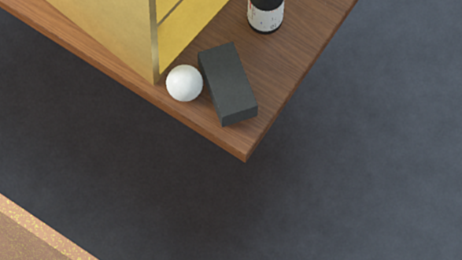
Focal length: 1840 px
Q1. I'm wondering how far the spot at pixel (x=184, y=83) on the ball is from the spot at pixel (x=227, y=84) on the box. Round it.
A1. 7 cm

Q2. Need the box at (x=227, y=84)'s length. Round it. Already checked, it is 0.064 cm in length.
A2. 0.064 cm can't be right. It looks like about 12 cm.

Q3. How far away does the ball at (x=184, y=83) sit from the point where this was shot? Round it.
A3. 285 cm

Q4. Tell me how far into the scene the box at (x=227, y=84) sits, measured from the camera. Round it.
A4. 286 cm

